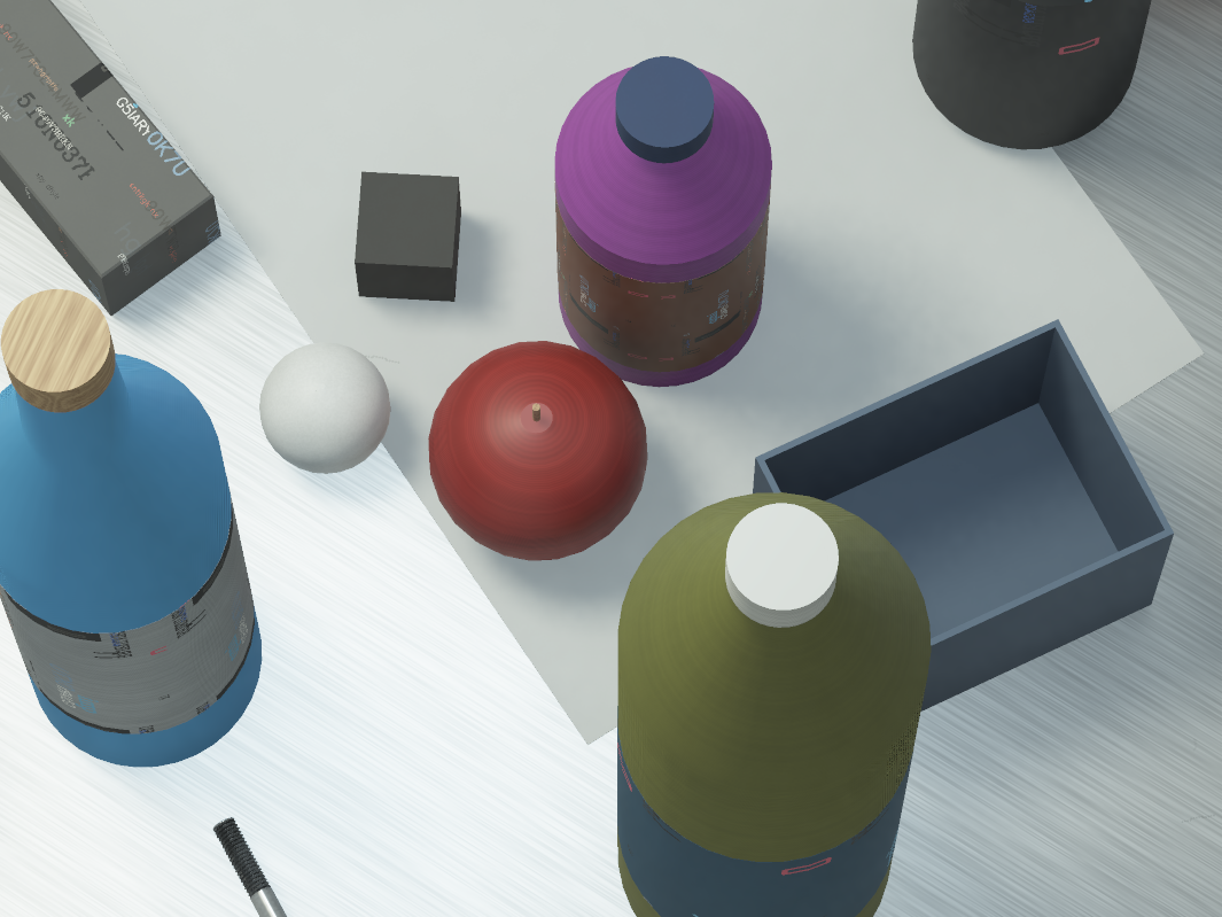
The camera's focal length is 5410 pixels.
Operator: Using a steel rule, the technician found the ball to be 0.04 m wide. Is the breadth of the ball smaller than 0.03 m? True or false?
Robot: false
